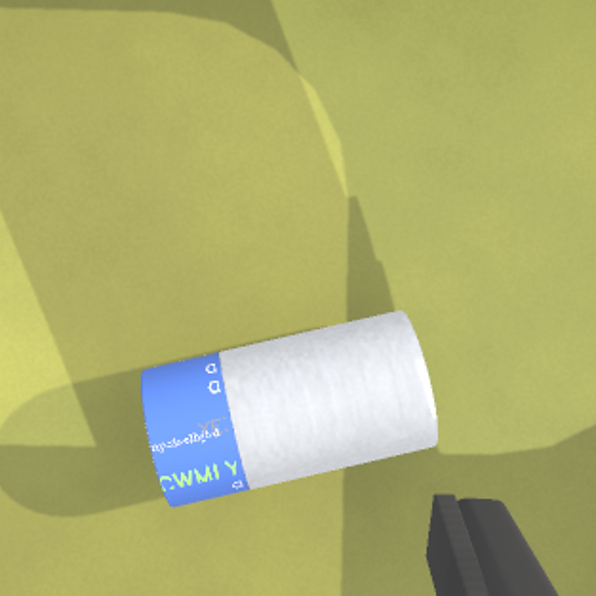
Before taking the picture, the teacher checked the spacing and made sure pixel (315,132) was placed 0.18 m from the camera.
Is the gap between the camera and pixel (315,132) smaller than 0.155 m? No
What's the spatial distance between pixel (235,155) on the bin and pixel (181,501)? 0.068 m
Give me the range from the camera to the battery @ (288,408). 0.152 m
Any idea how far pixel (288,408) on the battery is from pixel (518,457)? 0.054 m
